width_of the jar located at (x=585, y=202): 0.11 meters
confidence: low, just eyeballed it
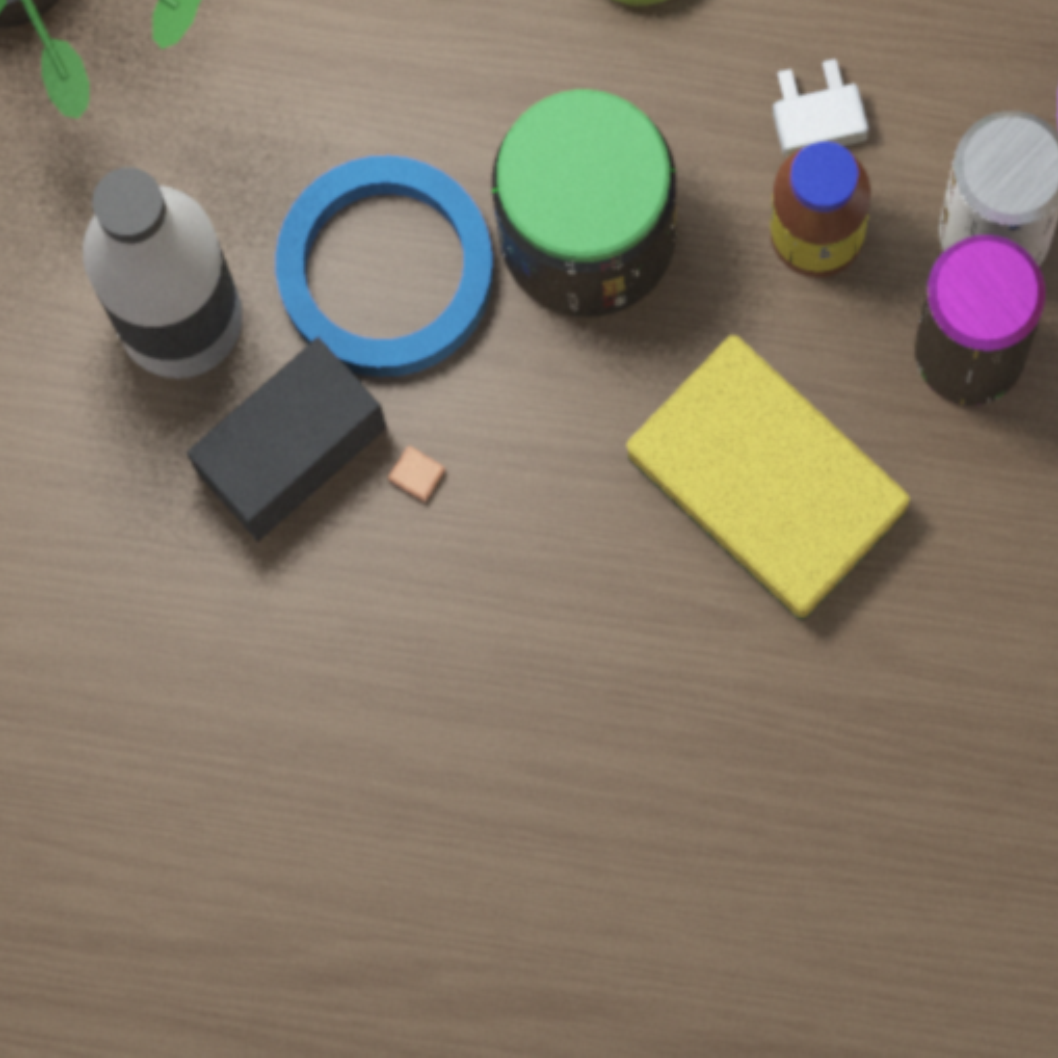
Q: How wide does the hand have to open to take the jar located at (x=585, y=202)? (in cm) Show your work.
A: Depth ≈ 223.7 cm
Endpoints: (493, 203), (676, 203)
Apparent span = 676 - 493 = 183 px
Focal length ≈ 4920 px
Real span = depth * apparent span / focal length = 223.7 * 183 / 4920 = 8.3 cm
